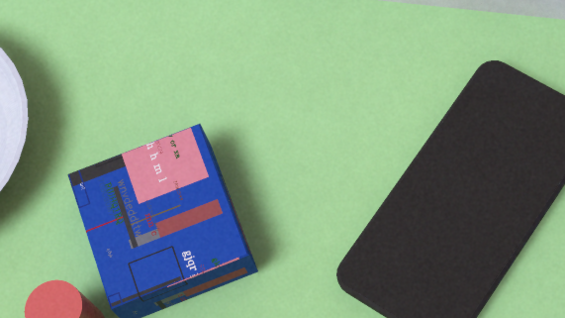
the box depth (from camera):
562 mm
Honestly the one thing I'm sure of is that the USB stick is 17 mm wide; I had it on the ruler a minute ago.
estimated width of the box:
74 mm
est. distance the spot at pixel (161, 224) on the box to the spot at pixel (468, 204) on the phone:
156 mm
